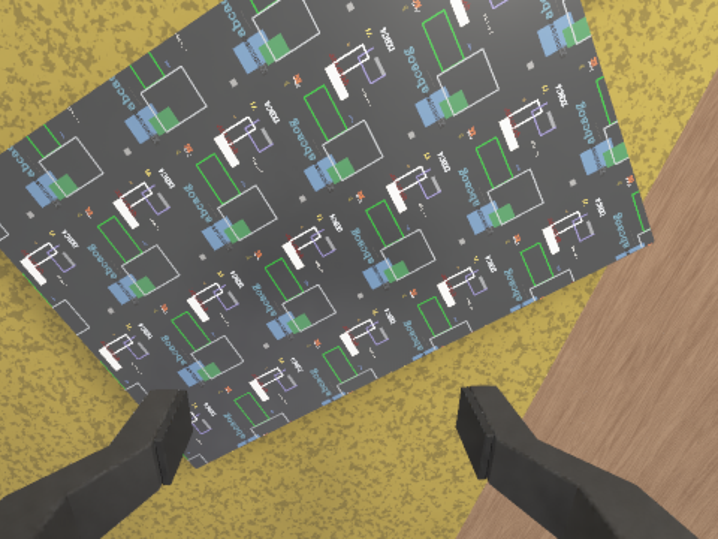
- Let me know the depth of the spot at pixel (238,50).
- 5.7 inches
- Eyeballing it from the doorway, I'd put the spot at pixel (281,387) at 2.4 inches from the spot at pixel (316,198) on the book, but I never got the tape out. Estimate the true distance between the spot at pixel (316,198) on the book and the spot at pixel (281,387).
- 3.7 inches
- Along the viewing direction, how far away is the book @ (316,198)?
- 6.5 inches
